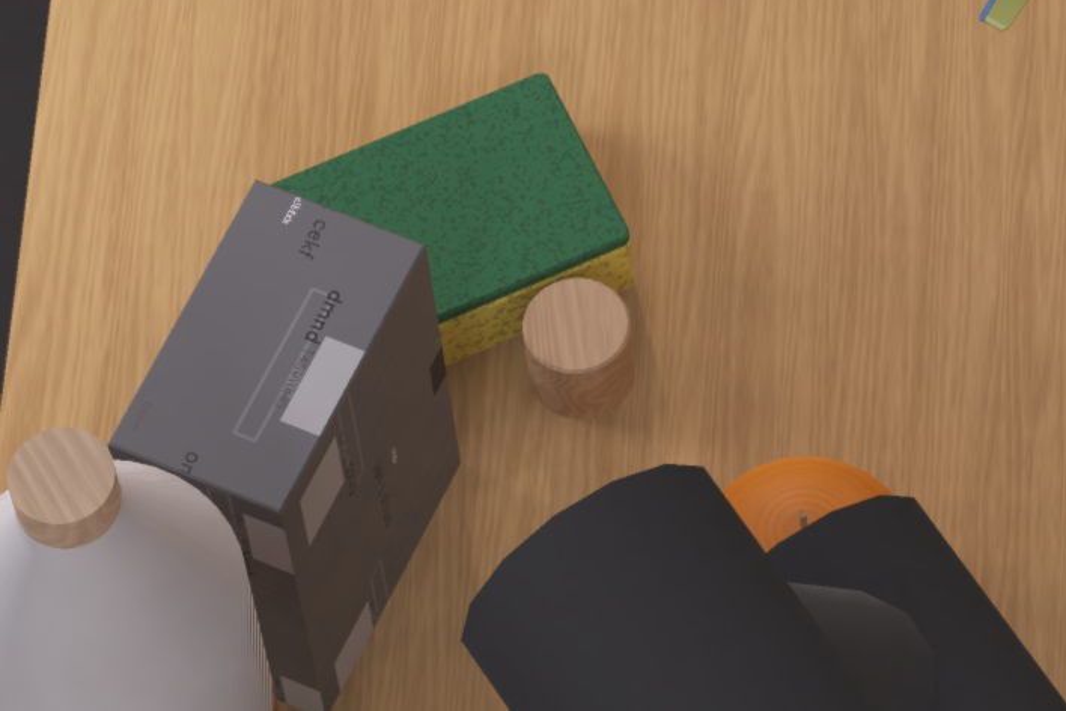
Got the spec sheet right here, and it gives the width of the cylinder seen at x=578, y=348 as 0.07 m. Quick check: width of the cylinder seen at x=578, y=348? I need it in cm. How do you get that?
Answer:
True size ≈ 7.0 cm (your figure)
There's nothing to calculate: the width is 7.0 cm.
